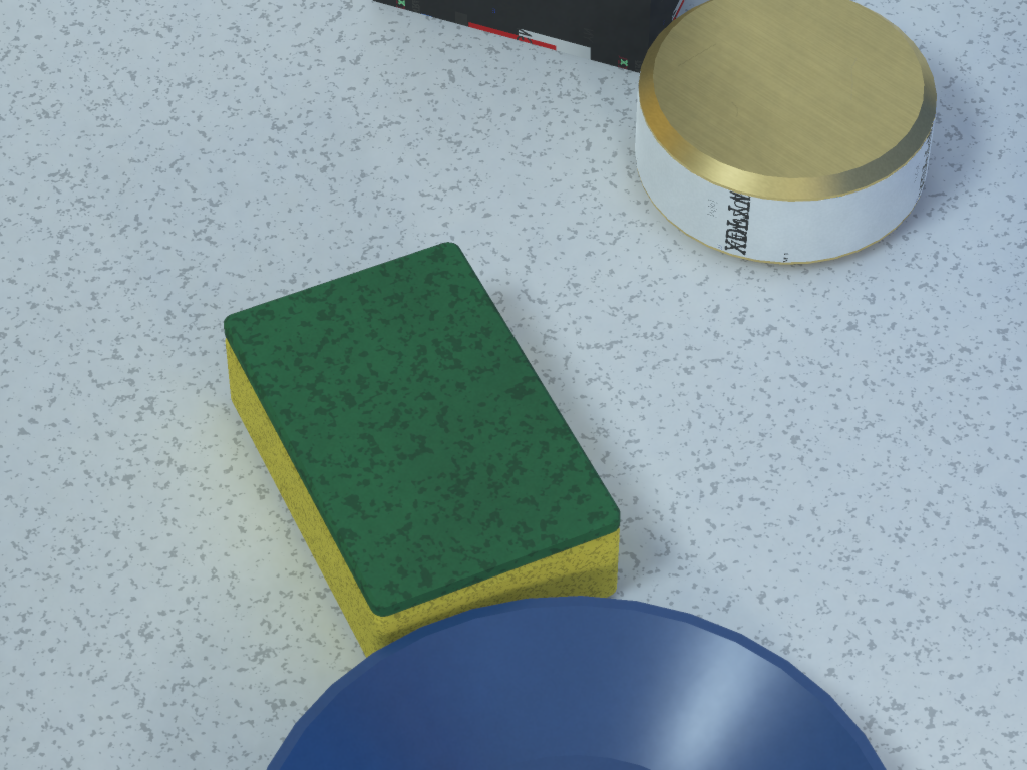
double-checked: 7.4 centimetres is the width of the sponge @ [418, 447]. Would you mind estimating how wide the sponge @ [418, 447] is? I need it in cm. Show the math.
Actual span = 7.4 cm (your figure)
Answer: 7.4 cm
